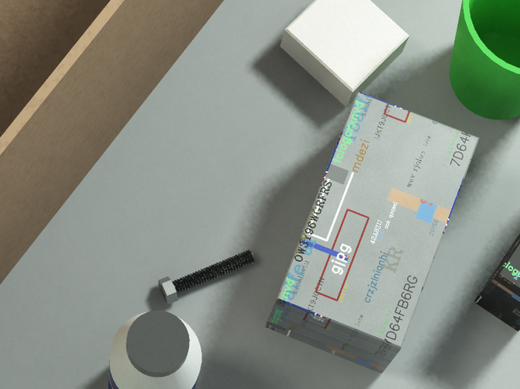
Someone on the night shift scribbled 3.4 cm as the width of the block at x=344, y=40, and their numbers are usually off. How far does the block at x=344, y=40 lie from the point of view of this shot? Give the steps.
Physical span ≈ 5.3 cm
Endpoints: (307, 7), (379, 73)
Span in the image = √((379 - 307)² + (73 - 7)²) = 98 px
Focal length ≈ 2110 px
Distance from the camera = focal length × physical span / span in the image = 2110 × 5.3 / 98 = 114.1 cm
